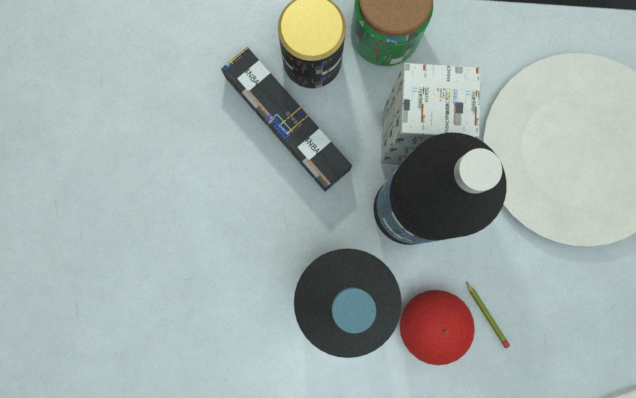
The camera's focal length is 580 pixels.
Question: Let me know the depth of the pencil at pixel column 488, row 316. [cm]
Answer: That's 69.5 cm.

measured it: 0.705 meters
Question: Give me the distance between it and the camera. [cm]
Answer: It's 70.5 cm, as stated.

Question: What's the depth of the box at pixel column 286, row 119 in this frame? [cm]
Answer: 69.7 cm from the camera.

